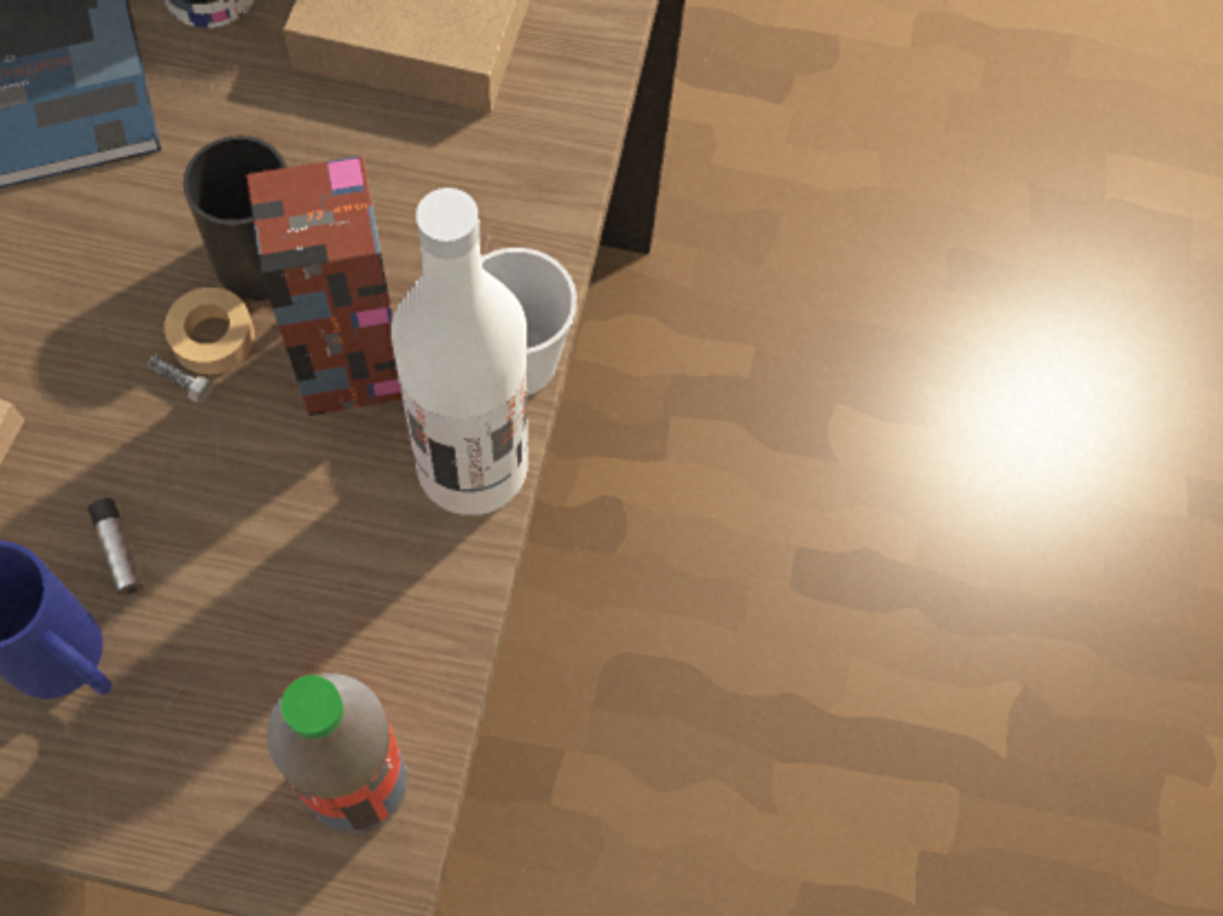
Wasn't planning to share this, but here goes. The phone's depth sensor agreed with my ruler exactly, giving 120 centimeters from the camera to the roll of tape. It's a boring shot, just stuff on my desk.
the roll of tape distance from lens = 120 centimeters
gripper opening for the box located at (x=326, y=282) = 8 centimeters
